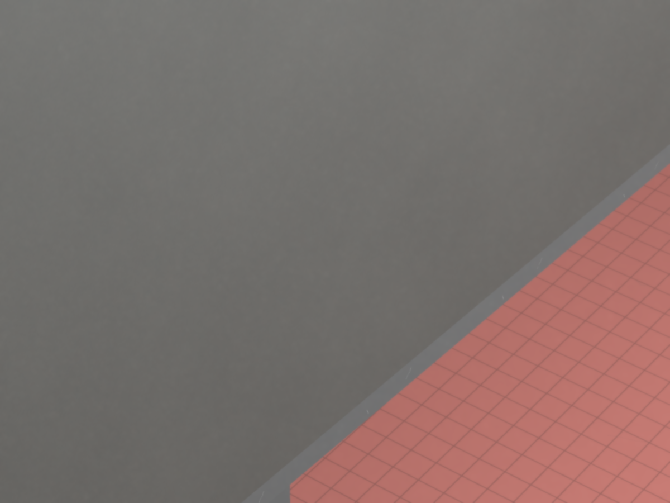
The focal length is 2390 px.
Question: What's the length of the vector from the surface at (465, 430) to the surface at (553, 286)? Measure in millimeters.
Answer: about 108 millimeters

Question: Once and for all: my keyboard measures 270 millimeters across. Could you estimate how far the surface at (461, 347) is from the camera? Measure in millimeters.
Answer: about 1071 millimeters

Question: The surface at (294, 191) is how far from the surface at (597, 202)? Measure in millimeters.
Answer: about 208 millimeters

